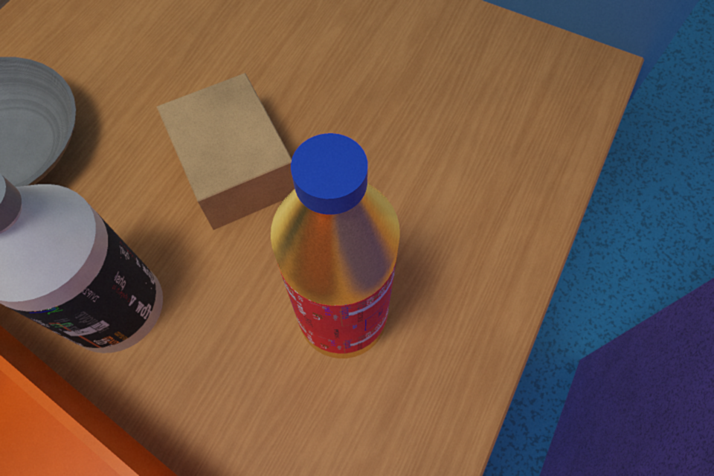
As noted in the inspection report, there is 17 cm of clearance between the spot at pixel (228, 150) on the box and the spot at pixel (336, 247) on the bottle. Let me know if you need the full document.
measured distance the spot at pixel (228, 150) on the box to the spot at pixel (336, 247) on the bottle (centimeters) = 17
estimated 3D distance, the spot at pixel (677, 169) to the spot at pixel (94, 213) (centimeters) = 128.6
